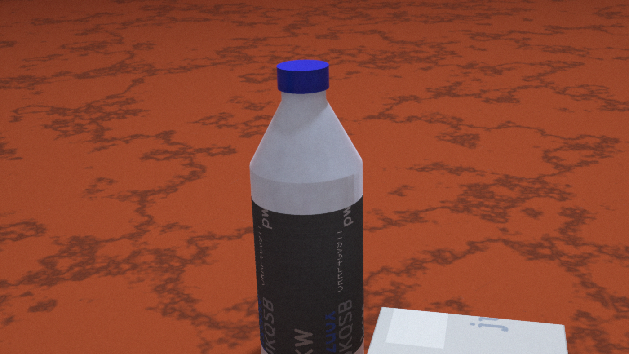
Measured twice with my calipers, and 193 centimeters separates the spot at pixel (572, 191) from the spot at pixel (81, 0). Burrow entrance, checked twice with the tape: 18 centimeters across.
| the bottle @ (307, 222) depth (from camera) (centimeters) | 42.7 |
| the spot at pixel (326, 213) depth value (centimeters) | 42.7 |
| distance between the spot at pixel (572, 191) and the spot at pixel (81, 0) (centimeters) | 193 |
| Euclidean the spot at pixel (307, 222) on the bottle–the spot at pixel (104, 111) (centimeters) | 74 |
